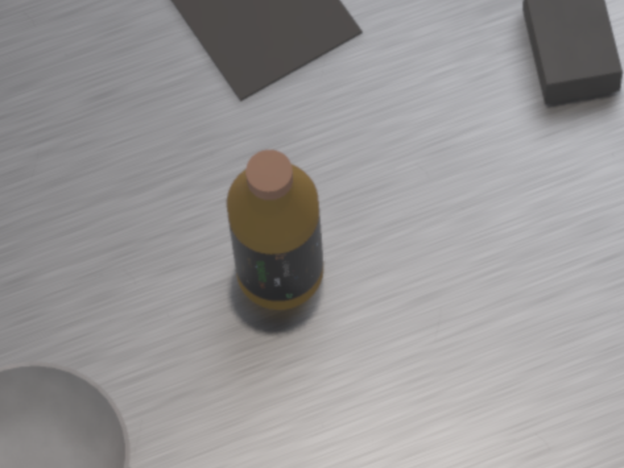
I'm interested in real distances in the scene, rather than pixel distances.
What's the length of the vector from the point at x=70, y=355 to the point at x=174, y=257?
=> Taking depth into account, the point at x=70, y=355 and the point at x=174, y=257 are 0.3 feet apart.
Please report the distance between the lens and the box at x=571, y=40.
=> Measured from the camera, the box at x=571, y=40 is 6.8 feet away.
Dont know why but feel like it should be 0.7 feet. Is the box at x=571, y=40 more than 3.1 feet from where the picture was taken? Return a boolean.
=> True
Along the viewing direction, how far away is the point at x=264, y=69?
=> The point at x=264, y=69 sits 6.9 feet from the camera.
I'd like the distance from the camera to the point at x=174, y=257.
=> The distance between the lens and the point at x=174, y=257 is 6.7 feet.
